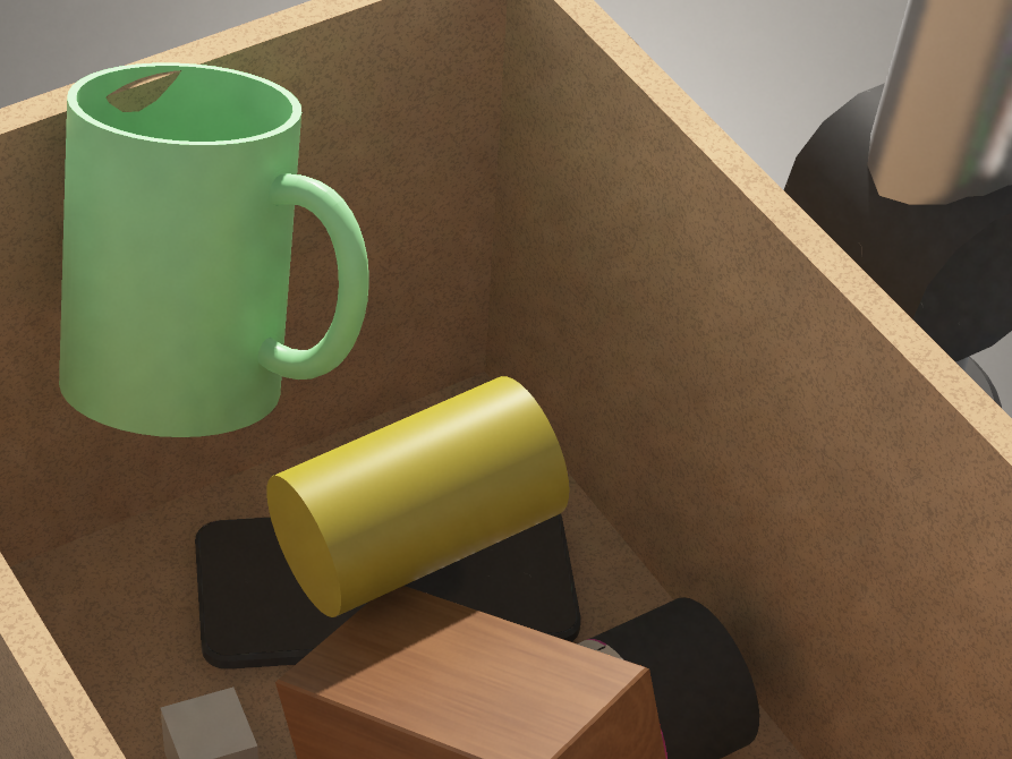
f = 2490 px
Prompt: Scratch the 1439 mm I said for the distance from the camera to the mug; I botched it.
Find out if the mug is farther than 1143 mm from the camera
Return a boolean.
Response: False

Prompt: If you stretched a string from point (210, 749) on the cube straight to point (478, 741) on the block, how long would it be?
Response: 207 mm

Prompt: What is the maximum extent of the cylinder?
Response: 93 mm

